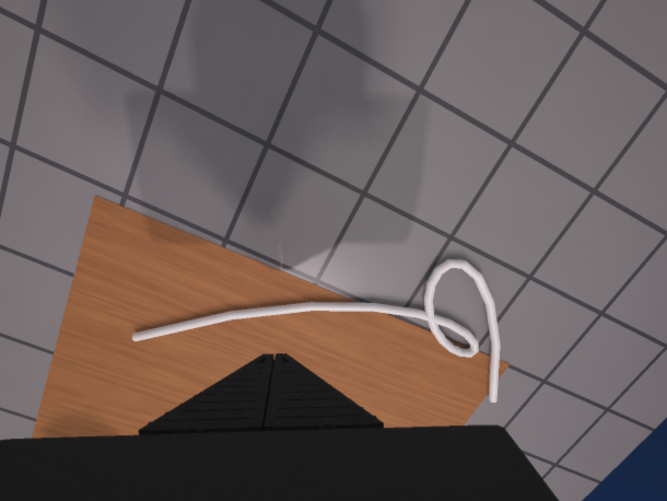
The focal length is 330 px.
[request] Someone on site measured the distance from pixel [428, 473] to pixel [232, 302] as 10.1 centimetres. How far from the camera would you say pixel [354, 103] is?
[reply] Depth: 11.5 centimetres.
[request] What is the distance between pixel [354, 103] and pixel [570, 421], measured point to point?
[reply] Straight line: 18.7 centimetres.
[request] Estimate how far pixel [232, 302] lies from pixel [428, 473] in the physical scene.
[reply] It comes to 10.1 centimetres.
